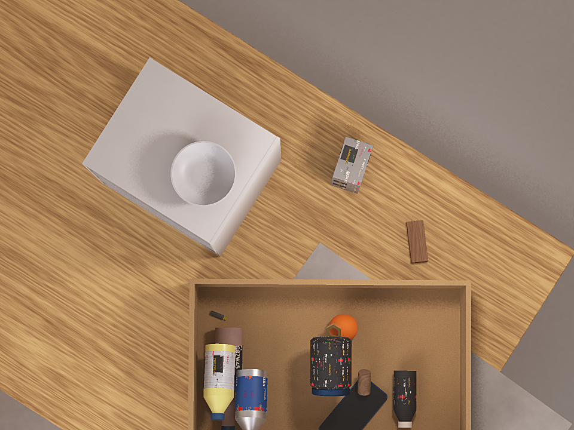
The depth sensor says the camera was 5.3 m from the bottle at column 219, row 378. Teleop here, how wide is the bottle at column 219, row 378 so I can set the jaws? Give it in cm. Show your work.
Distance ~ 530.0 cm (given)
Edges: (204, 381), (233, 382)
Size in the image = sqrt((233 - 204)**2 + (382 - 381)**2) = 29 px
Focal length ~ 2080 px
Physical size = distance * size in the image / focal length = 530.0 * 29 / 2080 = 7.4 cm
